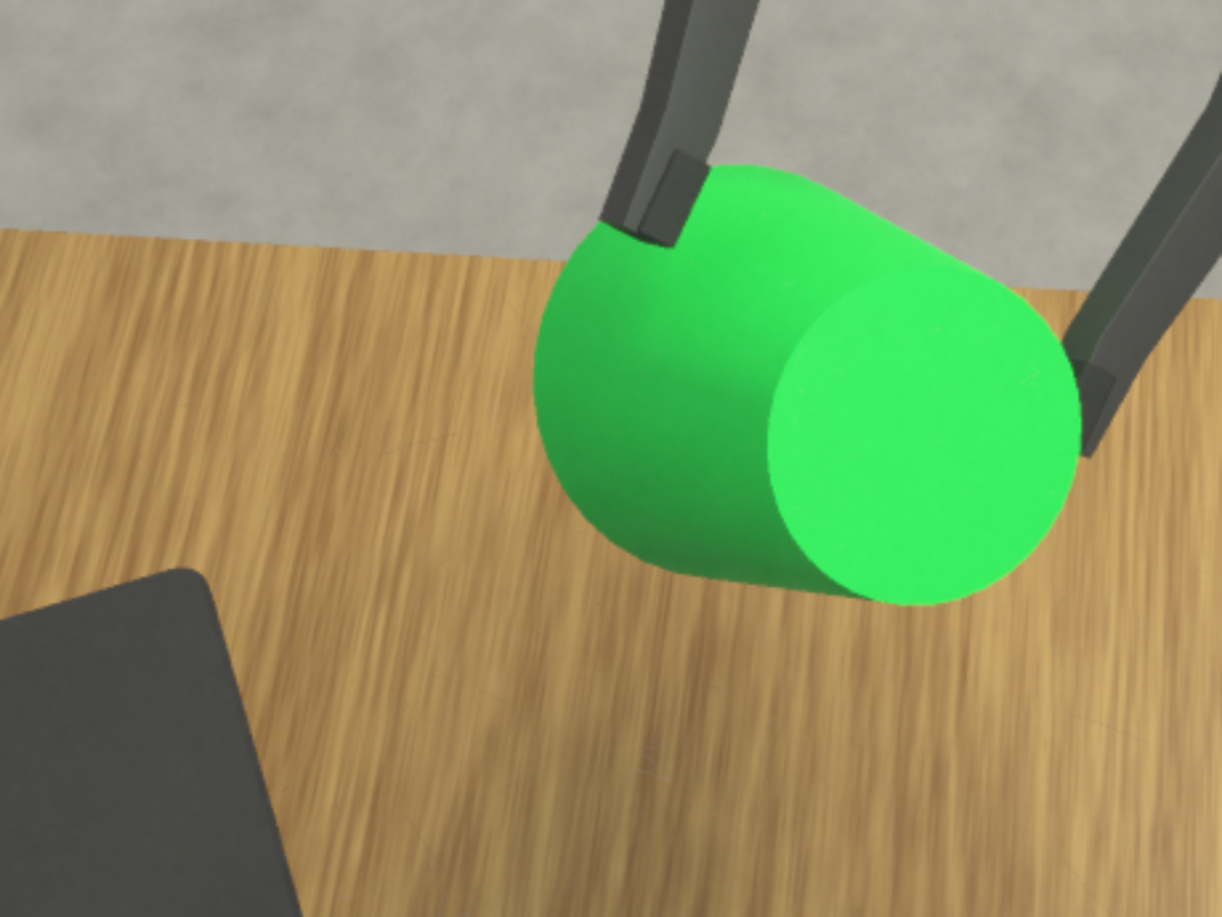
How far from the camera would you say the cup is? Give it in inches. 20.2 in
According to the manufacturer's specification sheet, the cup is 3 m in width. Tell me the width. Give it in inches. Roughly 3 in. The 3 m figure must have the wrong number or unit.
